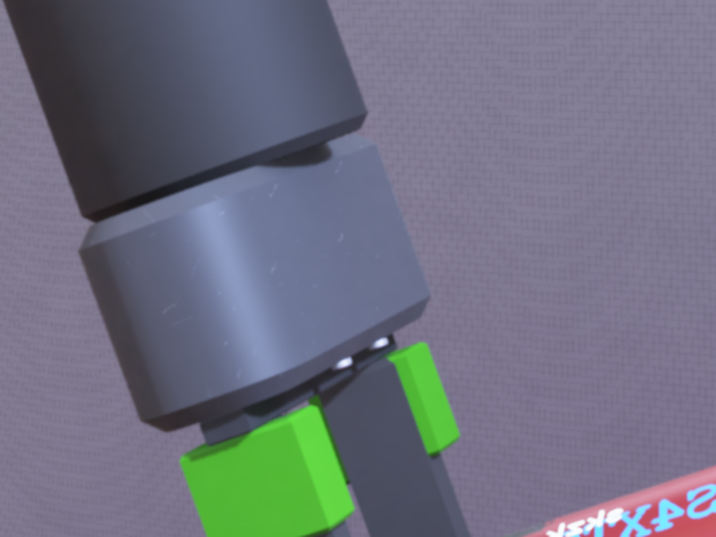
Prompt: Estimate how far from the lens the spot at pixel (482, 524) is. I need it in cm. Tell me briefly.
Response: About 485.9 cm from the camera.

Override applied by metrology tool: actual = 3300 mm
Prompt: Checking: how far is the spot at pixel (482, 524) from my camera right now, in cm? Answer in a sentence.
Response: The camera is 330 cm from the spot at pixel (482, 524).

